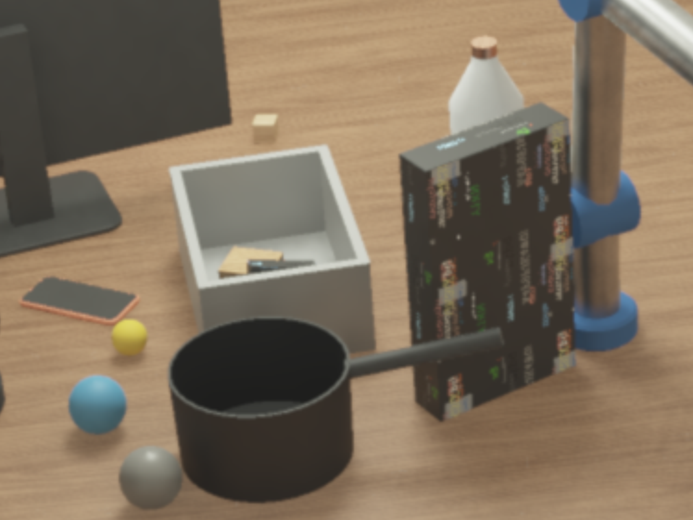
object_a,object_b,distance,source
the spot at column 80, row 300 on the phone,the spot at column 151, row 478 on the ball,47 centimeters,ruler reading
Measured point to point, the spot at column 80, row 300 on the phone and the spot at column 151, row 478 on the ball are 47 centimeters apart.
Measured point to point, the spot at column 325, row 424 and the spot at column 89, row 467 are 29 centimeters apart.
